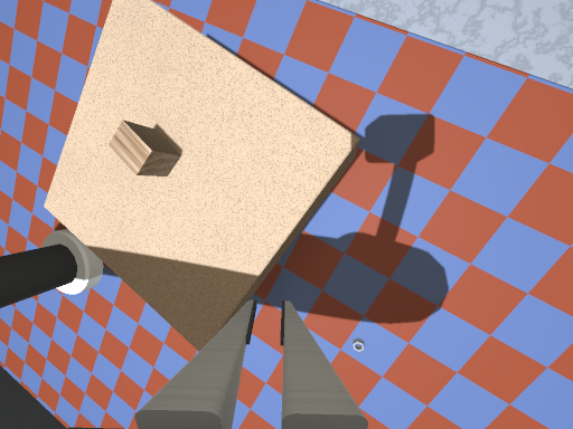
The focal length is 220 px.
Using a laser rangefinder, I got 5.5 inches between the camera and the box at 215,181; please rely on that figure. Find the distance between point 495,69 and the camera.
Around 6.5 inches.
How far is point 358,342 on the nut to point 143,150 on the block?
Around 9.5 inches.
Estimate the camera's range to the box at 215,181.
5.5 inches.
